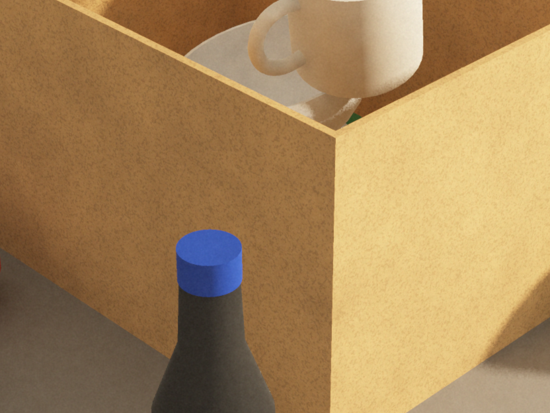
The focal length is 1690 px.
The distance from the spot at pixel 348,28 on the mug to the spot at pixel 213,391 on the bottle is 32 cm.
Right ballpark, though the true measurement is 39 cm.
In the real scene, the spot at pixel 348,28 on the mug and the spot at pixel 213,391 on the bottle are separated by 39 cm, point to point.
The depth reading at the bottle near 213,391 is 96 cm.
